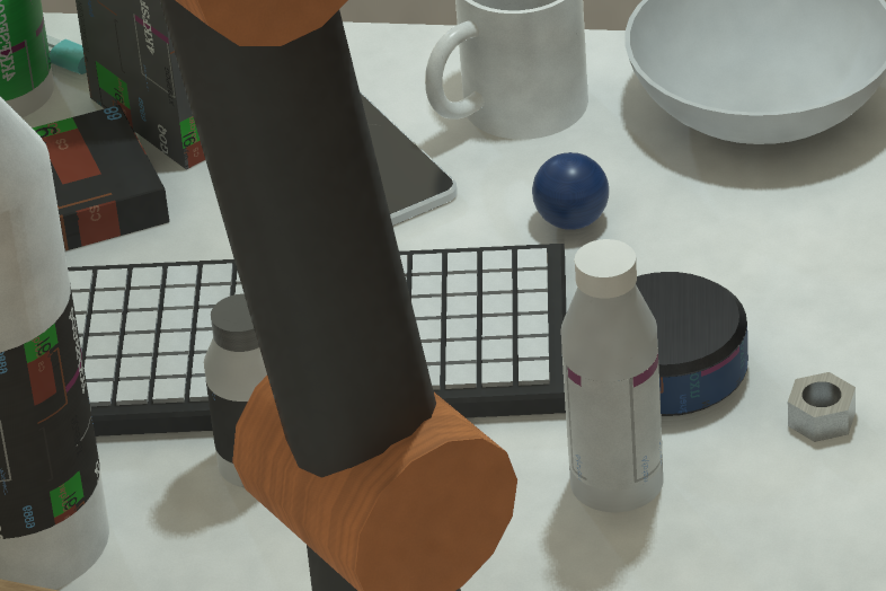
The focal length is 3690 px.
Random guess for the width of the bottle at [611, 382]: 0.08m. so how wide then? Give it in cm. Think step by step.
Distance from the camera ≈ 182.6 cm
Edge pixels: (564, 378), (659, 373)
Apparent span = sqrt((659 - 564)^2 + (378 - 373)^2) = 95 px
True span = distance from the camera * apparent span / focal length = 182.6 * 95 / 3690 = 4.7 cm
